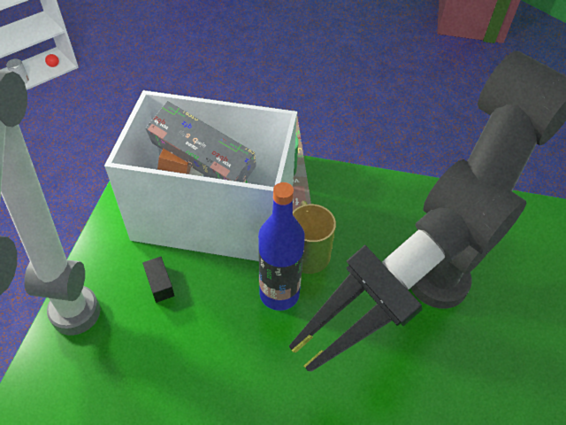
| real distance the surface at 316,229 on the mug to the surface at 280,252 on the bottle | 24 centimeters |
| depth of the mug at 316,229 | 109 centimeters |
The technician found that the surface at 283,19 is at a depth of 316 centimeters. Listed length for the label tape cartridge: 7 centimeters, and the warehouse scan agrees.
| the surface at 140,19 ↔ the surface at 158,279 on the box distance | 253 centimeters |
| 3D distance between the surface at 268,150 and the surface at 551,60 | 250 centimeters |
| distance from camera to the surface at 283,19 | 316 centimeters |
